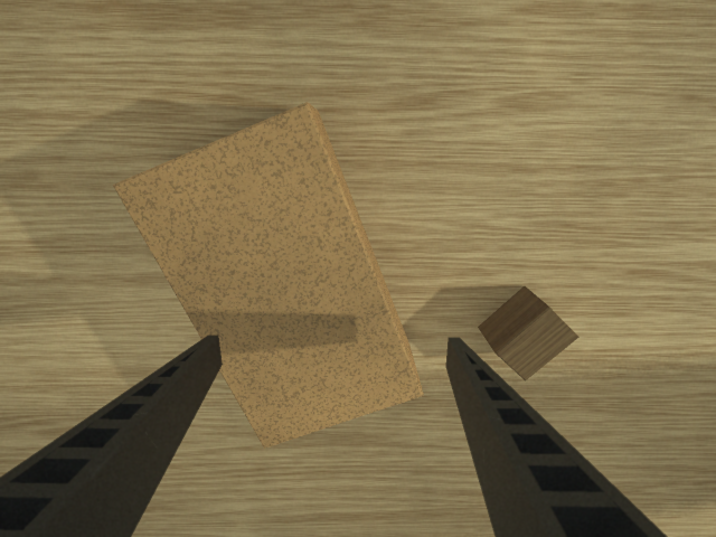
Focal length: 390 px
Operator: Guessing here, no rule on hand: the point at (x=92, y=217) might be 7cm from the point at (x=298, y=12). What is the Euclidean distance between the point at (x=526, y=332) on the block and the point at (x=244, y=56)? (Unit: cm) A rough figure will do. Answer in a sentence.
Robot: The point at (x=526, y=332) on the block and the point at (x=244, y=56) are 15cm apart.
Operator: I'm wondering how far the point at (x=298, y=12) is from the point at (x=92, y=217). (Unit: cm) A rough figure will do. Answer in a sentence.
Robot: Between the point at (x=92, y=217) and the point at (x=298, y=12), the distance is 12cm.
